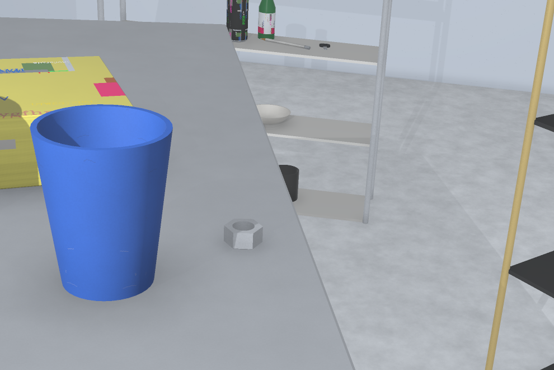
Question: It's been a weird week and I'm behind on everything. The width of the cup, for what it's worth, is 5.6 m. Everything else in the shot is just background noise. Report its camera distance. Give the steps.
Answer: 5.6 m can't be right, so I'll go by the picture.
Actual span ≈ 5.6 cm
Endpoints: (48, 213), (164, 188)
Apparent span = √((164 − 48)² + (213 − 188)²) = 119 px
Focal length ≈ 910 px
Depth = focal length × actual span ÷ apparent span = 910 × 5.6 ÷ 119 = 42.8 cm
